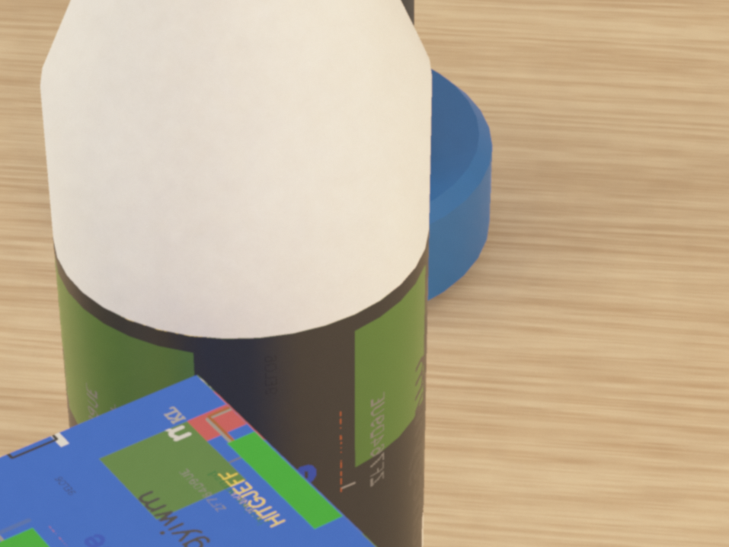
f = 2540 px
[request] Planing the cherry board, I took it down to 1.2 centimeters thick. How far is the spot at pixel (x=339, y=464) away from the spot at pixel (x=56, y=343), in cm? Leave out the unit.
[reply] 23.5
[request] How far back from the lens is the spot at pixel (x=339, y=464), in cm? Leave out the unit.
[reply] 51
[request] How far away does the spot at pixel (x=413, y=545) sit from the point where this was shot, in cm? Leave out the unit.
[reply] 54.8
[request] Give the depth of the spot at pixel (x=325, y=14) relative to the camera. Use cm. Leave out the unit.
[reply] 46.3
